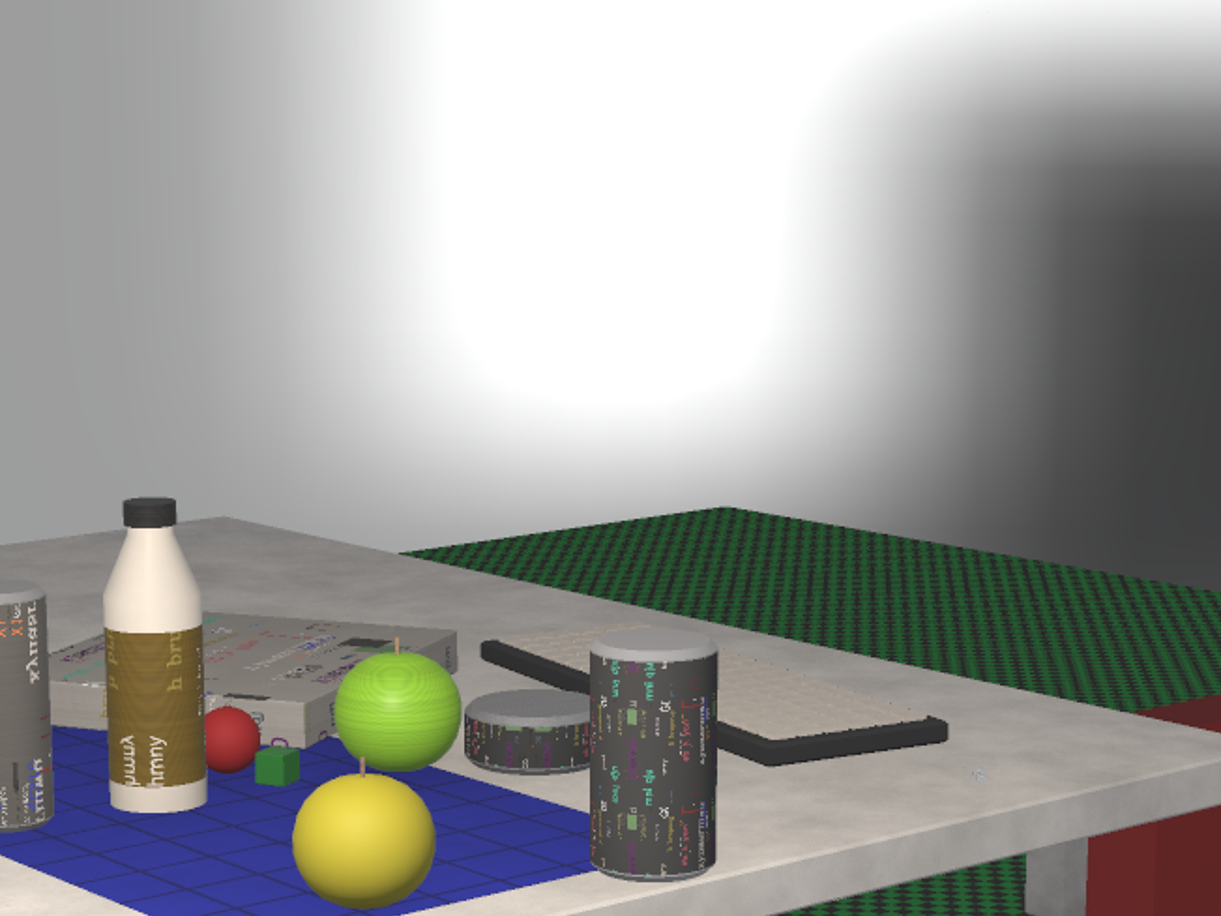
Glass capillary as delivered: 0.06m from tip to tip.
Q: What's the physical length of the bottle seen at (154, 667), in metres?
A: 0.18
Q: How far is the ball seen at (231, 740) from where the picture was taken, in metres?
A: 1.84
